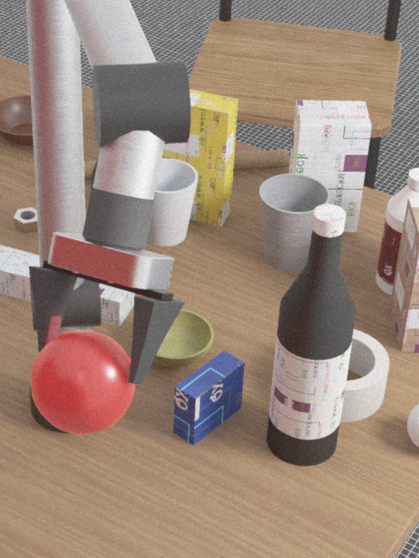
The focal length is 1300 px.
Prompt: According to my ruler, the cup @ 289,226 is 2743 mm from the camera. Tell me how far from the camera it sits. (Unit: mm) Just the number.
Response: 2743

